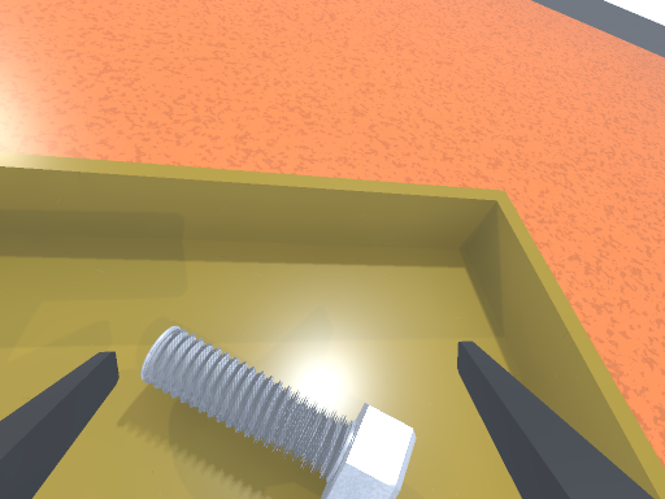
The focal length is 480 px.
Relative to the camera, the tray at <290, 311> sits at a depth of 19.3 centimeters.
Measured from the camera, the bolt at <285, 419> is 13.8 centimeters away.
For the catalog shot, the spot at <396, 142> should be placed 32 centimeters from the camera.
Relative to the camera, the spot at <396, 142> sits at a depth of 29.9 centimeters.
